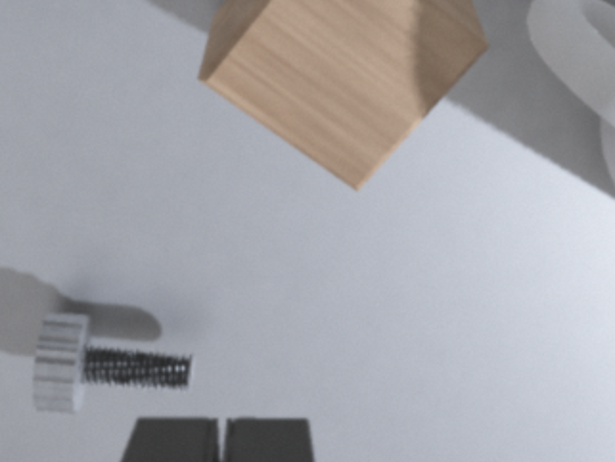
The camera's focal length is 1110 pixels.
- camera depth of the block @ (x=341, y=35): 20.3 centimetres
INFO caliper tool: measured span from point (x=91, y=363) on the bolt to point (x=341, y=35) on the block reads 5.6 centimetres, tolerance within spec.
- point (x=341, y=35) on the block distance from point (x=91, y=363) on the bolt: 5.6 centimetres
